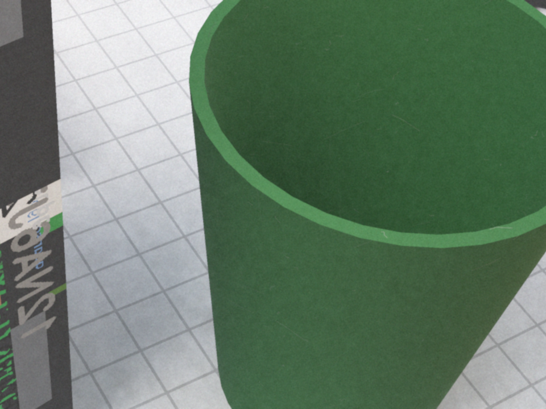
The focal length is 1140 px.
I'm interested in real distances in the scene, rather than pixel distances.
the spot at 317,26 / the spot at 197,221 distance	9cm
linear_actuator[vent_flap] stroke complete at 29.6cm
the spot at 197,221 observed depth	32.9cm
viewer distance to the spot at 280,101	26.7cm
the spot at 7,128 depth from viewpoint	18.6cm
